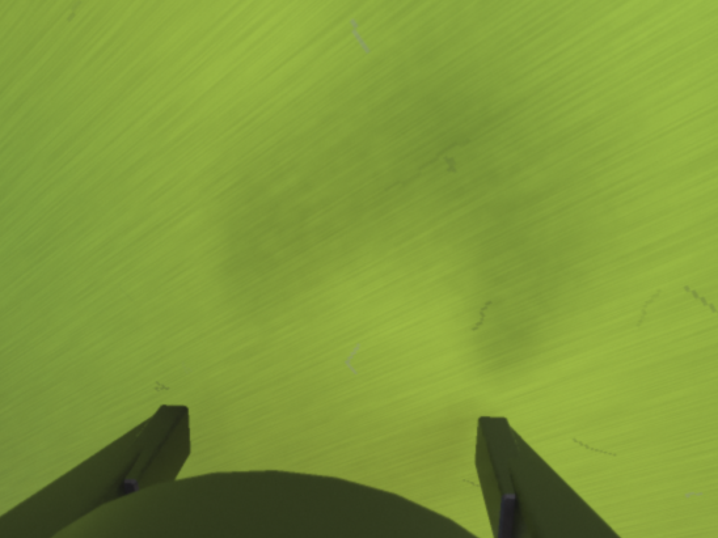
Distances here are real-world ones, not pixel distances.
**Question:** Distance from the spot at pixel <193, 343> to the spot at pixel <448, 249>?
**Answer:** About 74 mm

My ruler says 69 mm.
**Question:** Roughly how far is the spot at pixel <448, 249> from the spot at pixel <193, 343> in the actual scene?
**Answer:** 69 mm

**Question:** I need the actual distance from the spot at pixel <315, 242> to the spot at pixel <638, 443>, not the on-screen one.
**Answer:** About 84 mm

